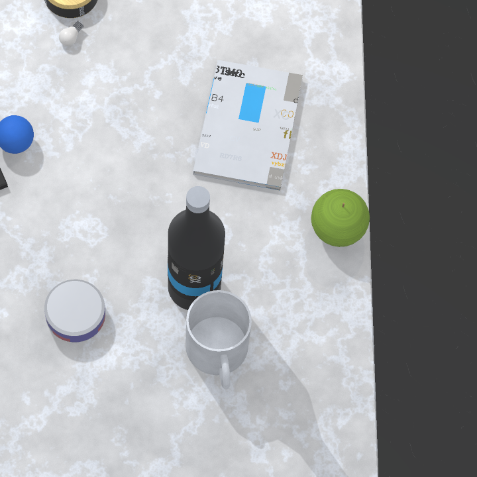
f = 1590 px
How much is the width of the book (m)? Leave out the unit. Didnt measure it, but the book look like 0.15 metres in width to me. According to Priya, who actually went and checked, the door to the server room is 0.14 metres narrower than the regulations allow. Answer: 0.13
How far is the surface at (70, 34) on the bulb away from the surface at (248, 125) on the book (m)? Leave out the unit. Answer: 0.31
